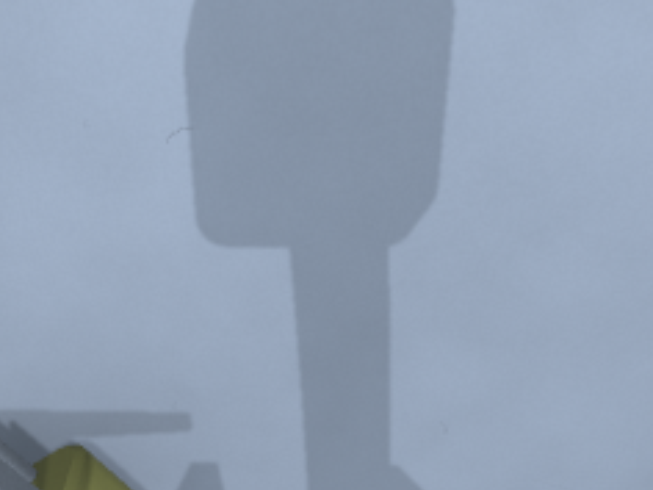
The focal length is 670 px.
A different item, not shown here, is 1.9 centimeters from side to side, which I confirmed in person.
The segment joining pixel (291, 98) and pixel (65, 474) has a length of 8.8 centimeters.
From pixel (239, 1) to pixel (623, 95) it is 6.4 centimeters.
